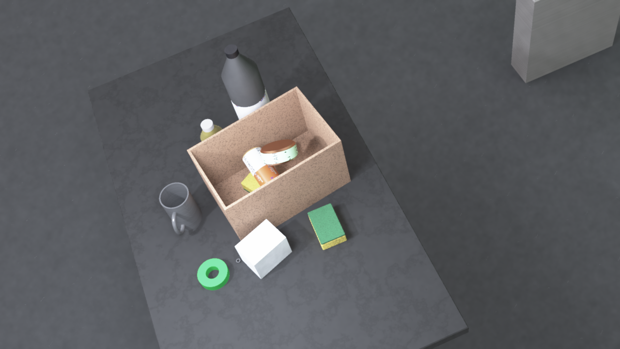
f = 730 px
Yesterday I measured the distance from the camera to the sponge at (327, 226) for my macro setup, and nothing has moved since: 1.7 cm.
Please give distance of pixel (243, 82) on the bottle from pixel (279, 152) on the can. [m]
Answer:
0.2 m.
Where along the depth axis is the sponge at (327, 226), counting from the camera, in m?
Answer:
It looks closer to 1.7 m, so I'd double-check that 1.7 cm.
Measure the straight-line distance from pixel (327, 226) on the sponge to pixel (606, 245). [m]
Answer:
1.1 m.
